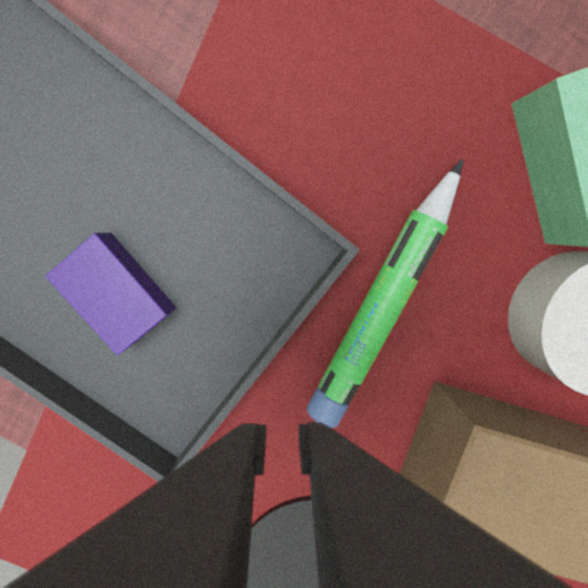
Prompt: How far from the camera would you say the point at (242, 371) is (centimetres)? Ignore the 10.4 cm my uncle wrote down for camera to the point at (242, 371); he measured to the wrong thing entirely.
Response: 19.4 cm

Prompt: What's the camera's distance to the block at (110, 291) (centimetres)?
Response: 17.1 cm

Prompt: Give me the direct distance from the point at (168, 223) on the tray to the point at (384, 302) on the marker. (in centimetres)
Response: 10.1 cm

